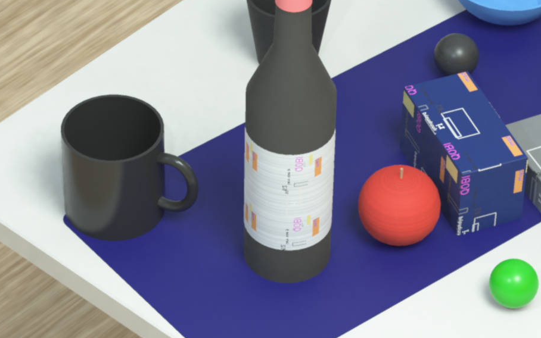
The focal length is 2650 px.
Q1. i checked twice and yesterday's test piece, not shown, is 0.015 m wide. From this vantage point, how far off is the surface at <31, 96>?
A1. Approximately 3.56 m

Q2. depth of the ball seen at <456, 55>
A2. Approximately 2.47 m

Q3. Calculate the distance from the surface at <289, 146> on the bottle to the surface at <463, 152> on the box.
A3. Approximately 0.2 m

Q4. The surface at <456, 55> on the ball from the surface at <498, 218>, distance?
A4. Approximately 0.2 m

